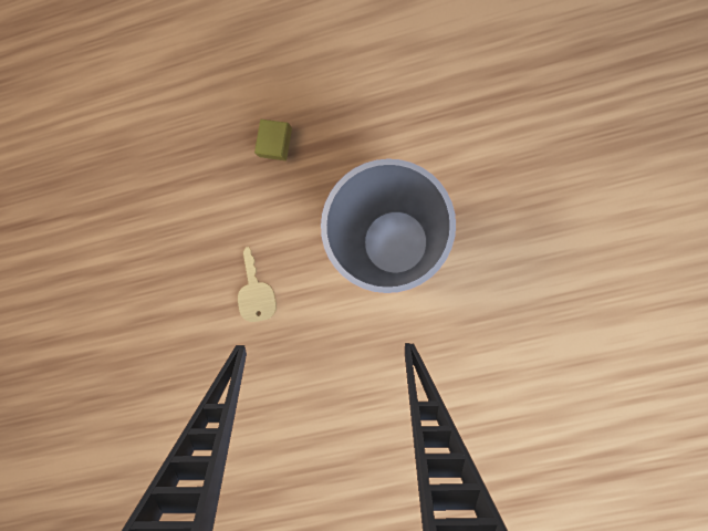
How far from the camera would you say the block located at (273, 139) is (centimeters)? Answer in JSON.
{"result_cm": 34.5}
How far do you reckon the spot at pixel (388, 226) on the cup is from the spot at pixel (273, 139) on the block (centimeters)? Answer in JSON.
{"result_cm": 10.1}
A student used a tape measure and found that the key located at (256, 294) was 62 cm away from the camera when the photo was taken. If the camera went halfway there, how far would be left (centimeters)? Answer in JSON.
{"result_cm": 31}
